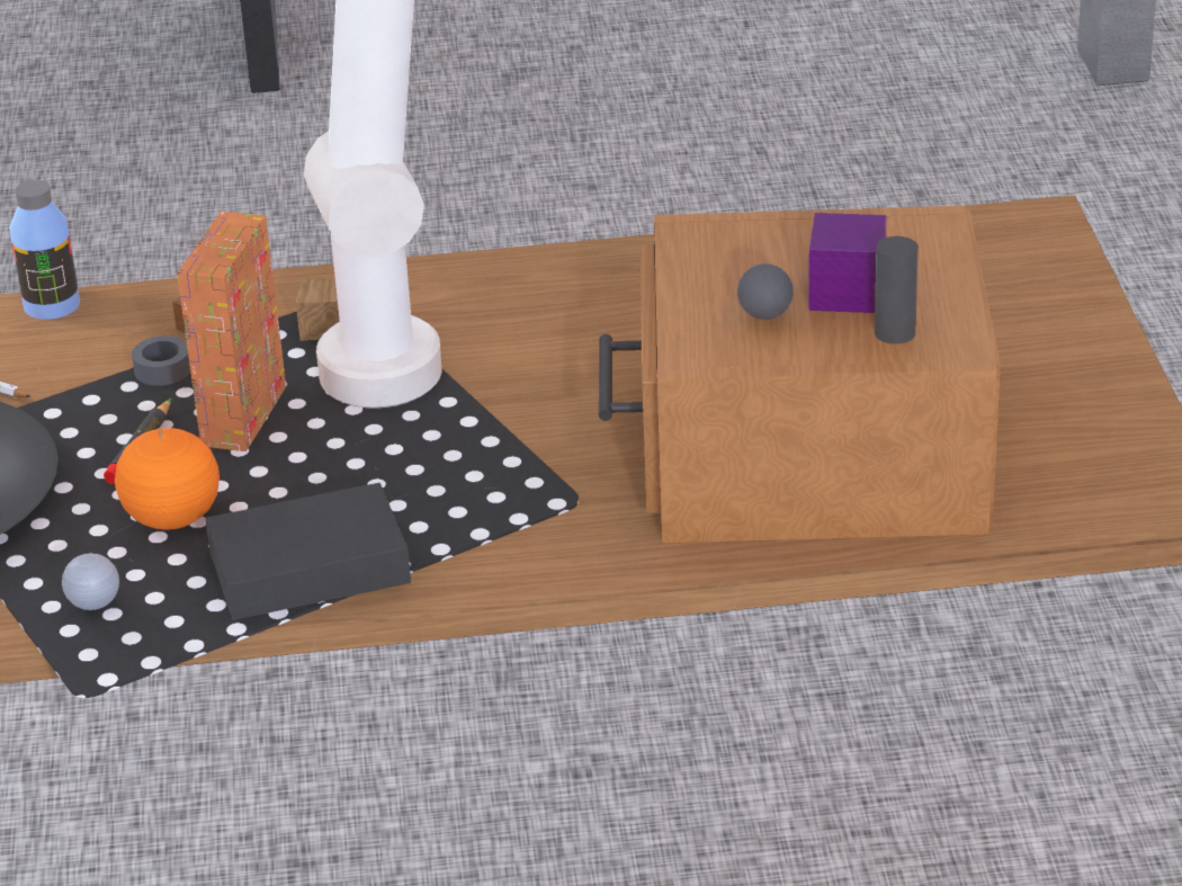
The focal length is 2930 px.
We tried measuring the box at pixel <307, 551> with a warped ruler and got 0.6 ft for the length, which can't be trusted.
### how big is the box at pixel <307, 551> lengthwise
0.5 ft.

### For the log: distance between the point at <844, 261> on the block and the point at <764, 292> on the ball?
0.2 ft.

